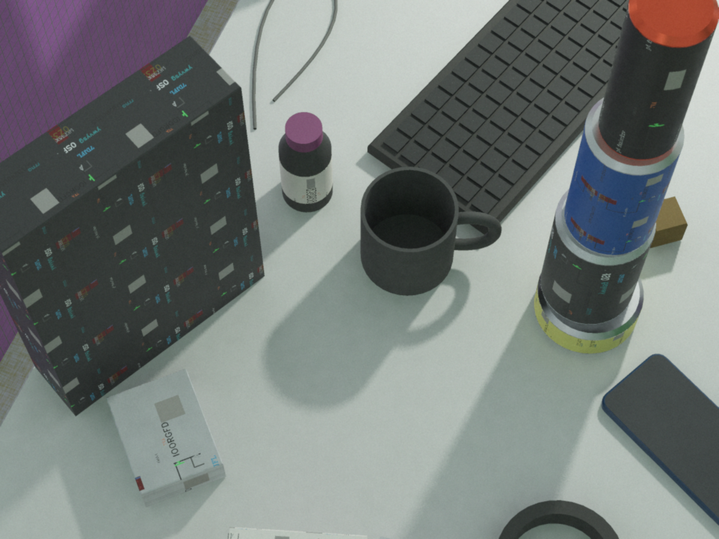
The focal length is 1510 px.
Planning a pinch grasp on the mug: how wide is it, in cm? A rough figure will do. 10 centimetres
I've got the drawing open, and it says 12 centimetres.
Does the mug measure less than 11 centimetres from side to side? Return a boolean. False
